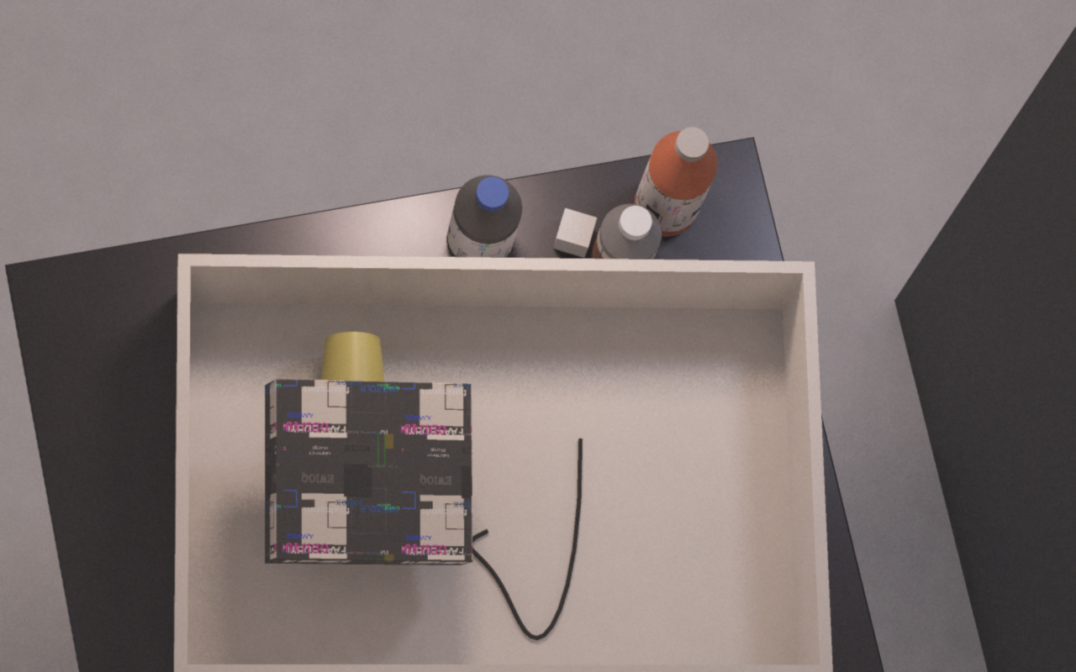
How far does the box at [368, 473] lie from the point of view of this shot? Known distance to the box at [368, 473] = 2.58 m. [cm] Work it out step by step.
Distance from the camera = 258.0 cm, as given
No estimate is needed, so the answer is 258.0 cm.
